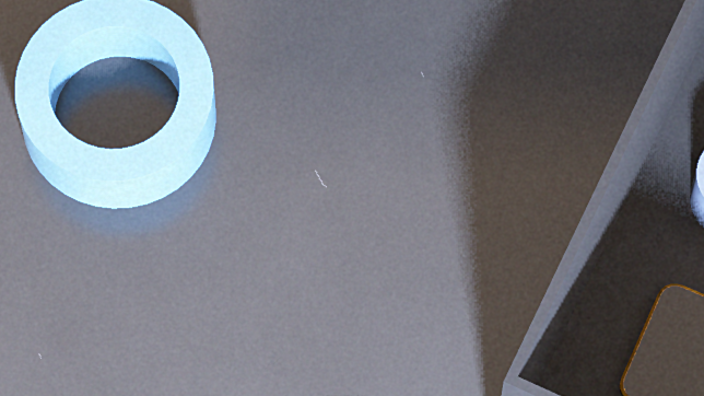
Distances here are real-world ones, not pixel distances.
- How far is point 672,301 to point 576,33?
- 0.18 m
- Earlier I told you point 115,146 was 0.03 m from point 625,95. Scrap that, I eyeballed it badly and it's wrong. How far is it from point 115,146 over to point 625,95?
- 0.3 m
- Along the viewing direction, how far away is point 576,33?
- 2.15 m
